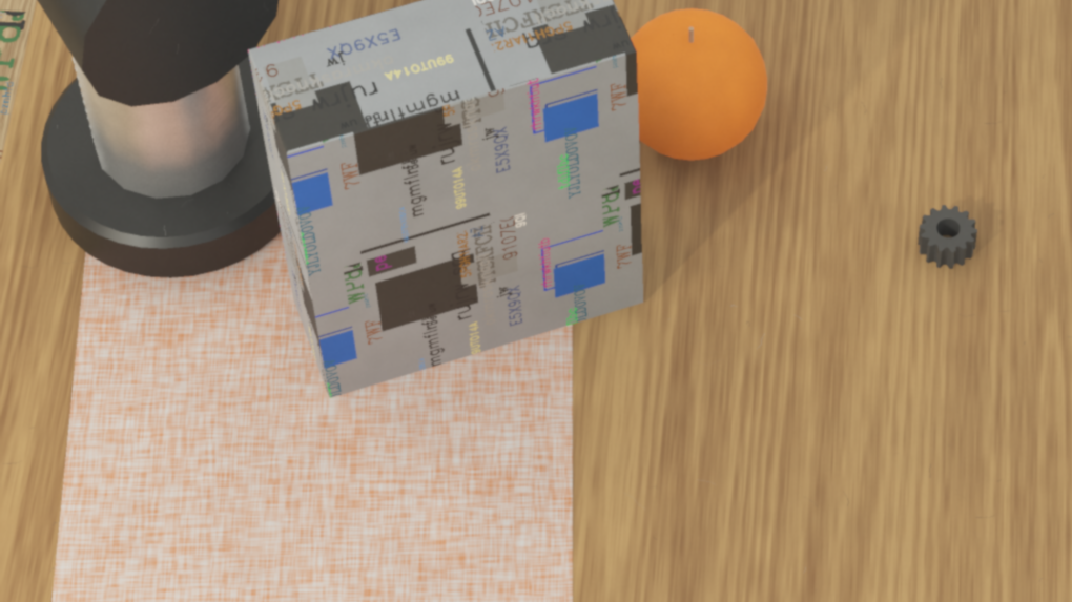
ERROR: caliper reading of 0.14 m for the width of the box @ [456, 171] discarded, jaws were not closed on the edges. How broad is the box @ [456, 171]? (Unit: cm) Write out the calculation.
Depth ≈ 160.6 cm
Edge pixels: (281, 226), (638, 124)
Size in pixels = √((638 - 281)² + (226 - 124)²) = 371 px
Focal length ≈ 3330 px
True size = depth × size in pixels / focal length = 160.6 × 371 / 3330 = 17.9 cm
